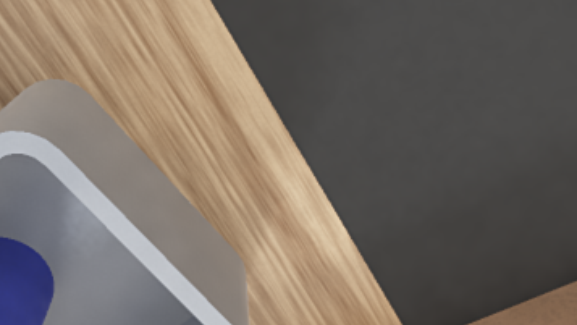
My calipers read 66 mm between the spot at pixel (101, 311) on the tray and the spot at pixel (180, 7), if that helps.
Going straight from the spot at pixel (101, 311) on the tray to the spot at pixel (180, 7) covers 66 mm.
